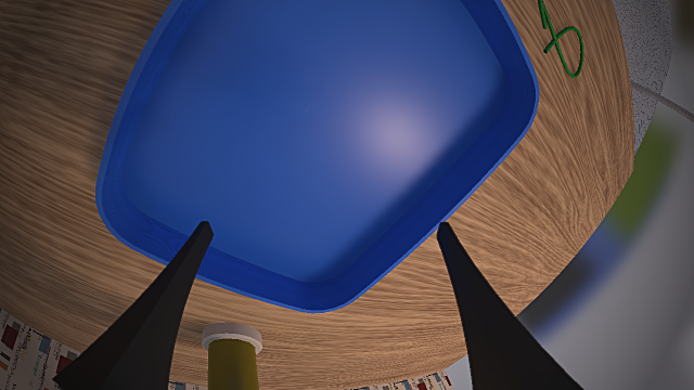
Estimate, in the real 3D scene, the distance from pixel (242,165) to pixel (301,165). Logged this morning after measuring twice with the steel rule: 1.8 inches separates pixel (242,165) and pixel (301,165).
It's 1.8 inches.

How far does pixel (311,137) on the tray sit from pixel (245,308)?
It comes to 9 inches.

